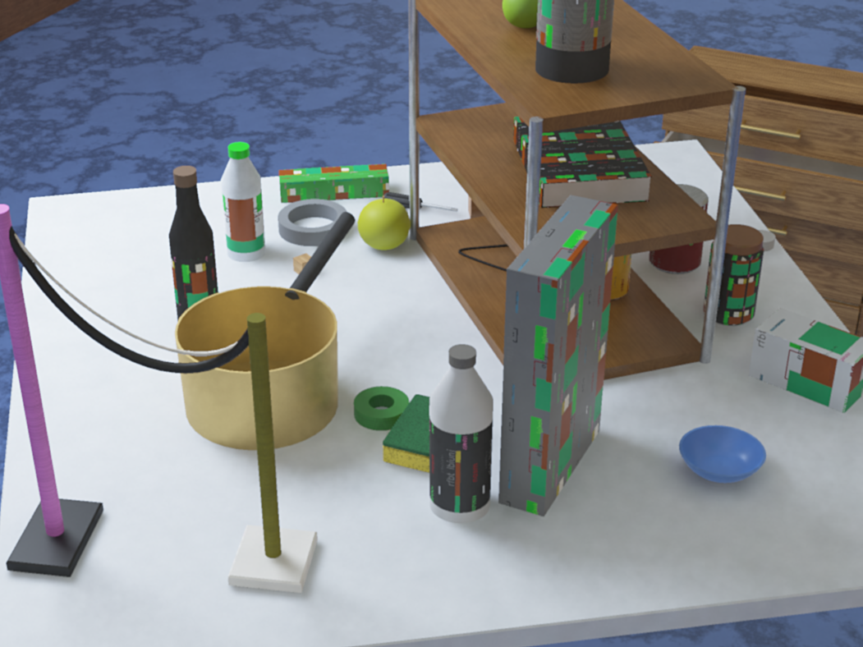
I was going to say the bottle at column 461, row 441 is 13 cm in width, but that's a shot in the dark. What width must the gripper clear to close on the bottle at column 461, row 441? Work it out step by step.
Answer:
Distance ≈ 160.9 cm
Edge pixels: (429, 433), (492, 433)
Span in pixels = 492 - 429 = 63 px
Focal length ≈ 1470 px
Physical span = distance * span in pixels / focal length = 160.9 * 63 / 1470 = 6.9 cm
